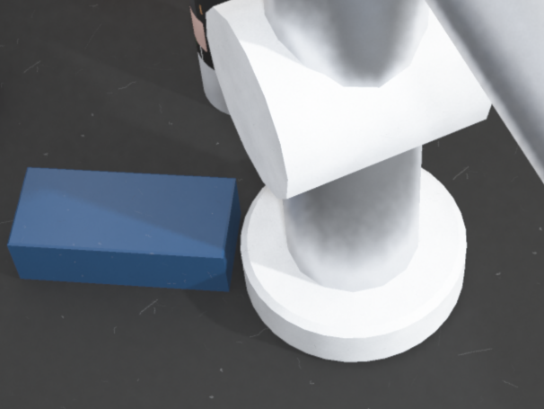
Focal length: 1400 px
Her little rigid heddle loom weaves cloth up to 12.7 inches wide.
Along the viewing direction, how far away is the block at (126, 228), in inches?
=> 31.5 inches
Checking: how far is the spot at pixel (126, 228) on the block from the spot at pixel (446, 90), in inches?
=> 9.4 inches
